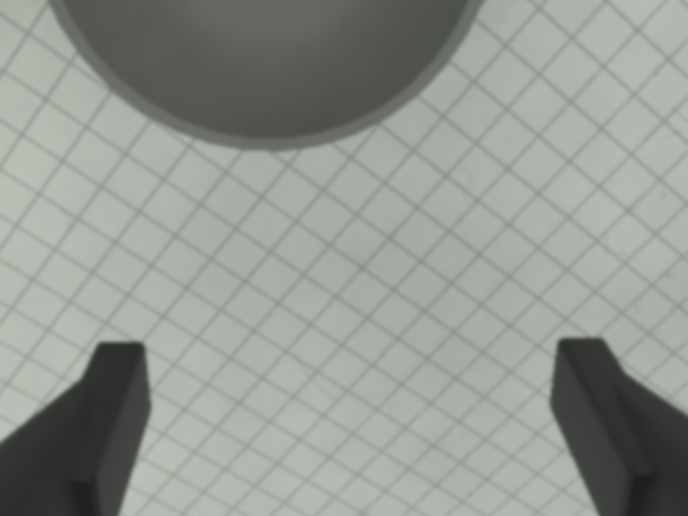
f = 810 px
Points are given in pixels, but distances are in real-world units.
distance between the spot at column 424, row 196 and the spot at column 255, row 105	54 mm
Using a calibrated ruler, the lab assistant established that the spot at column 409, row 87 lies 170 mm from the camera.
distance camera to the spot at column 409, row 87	170 mm
